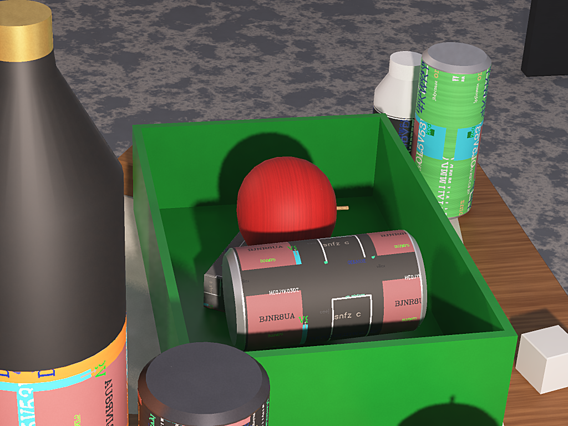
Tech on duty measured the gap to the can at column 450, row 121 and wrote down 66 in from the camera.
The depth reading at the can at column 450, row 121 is 66 in.
